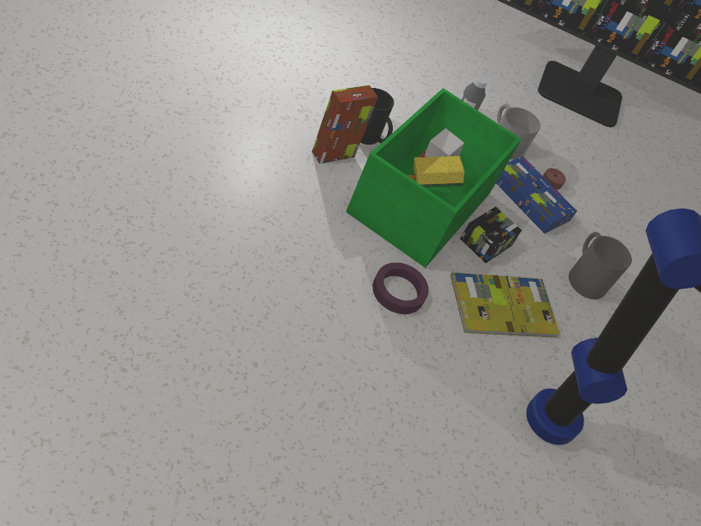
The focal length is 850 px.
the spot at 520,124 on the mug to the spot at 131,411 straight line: 4 ft
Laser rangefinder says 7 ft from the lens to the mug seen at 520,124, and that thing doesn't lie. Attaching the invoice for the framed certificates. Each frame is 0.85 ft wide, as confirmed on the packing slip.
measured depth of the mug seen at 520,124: 7 ft
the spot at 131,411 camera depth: 5 ft
